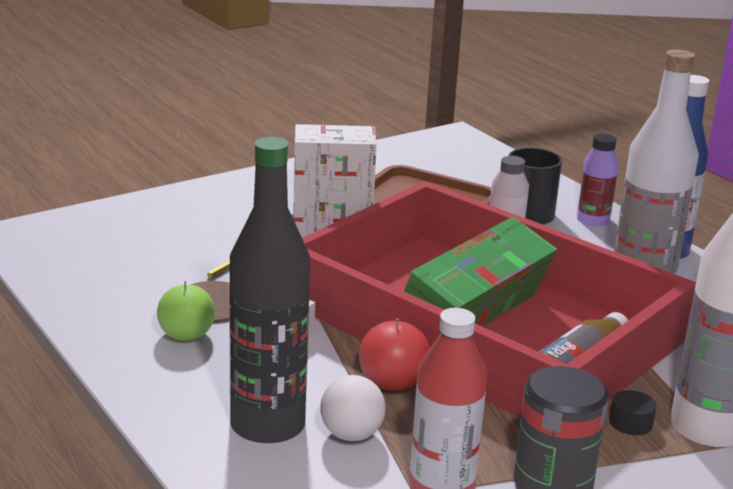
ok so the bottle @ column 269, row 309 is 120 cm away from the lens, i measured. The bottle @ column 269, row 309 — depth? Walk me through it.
Distance ≈ 120.0 cm, as given
There's nothing to calculate: the depth is 120.0 cm.
